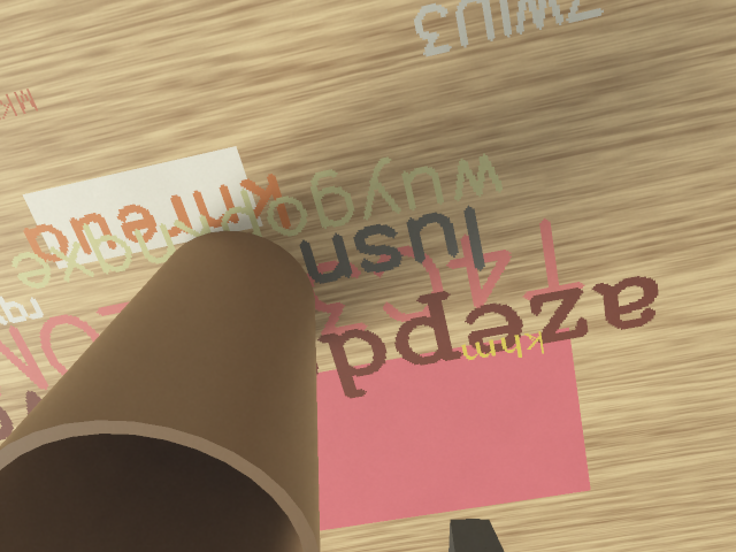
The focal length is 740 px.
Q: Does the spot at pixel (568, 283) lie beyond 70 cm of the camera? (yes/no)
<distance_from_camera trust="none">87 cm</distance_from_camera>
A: No
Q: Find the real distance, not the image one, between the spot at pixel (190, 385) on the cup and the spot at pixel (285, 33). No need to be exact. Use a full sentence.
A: The straight-line distance between the spot at pixel (190, 385) on the cup and the spot at pixel (285, 33) is 10 cm.
